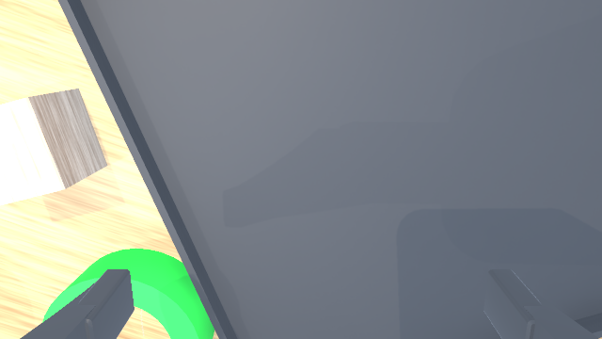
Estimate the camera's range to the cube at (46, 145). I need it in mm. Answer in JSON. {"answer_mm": 115}
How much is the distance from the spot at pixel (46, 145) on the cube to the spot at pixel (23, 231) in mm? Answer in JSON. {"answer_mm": 49}
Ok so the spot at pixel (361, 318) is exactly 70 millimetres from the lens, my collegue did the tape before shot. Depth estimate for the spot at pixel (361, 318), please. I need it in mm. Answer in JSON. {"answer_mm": 70}
